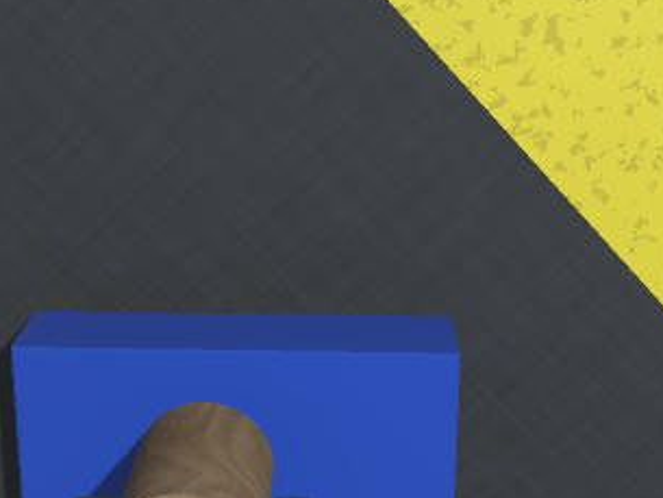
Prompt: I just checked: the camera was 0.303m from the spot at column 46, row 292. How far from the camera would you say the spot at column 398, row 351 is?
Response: 0.28m

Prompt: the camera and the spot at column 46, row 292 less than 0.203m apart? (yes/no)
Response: no

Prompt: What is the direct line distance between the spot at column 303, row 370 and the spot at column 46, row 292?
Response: 0.072m

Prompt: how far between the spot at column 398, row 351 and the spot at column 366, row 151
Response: 0.05m

